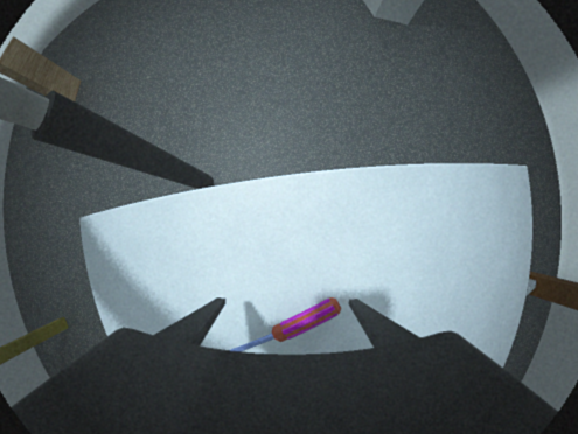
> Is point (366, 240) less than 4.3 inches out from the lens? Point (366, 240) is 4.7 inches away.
no
